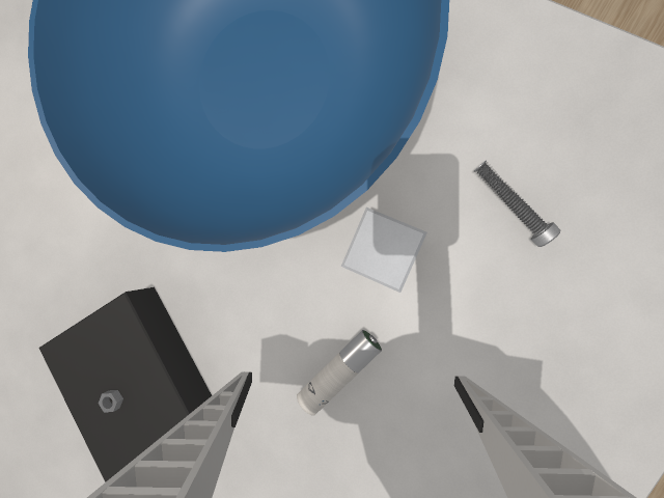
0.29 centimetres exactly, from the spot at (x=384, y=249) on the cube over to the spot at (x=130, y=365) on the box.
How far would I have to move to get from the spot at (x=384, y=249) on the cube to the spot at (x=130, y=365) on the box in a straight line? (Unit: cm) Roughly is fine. I think there's been a mix-up: it looks like 15 centimetres, not 0.29 centimetres.
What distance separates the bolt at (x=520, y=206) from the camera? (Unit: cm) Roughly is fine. 19 centimetres
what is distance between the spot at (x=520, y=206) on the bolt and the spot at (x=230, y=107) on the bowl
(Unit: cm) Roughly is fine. 16 centimetres
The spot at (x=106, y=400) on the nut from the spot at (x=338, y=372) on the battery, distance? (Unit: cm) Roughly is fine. 12 centimetres
